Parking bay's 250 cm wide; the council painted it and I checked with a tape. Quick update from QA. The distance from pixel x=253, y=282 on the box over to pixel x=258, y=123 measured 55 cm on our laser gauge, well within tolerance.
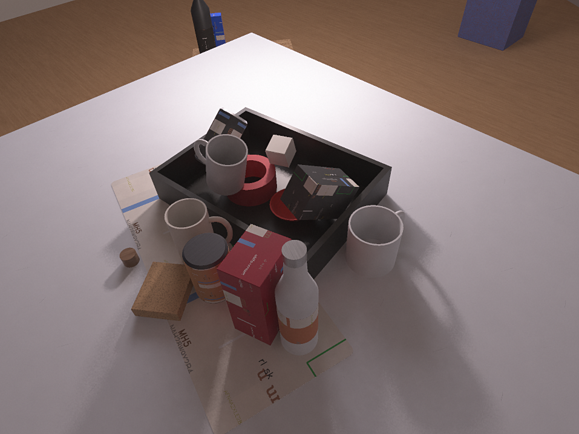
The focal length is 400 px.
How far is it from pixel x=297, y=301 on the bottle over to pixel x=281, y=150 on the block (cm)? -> 39.2 cm
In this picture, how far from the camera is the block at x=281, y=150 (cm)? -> 81.6 cm
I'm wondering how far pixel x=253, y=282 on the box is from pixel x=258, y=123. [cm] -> 55 cm
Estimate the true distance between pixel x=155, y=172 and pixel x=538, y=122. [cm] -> 241.7 cm
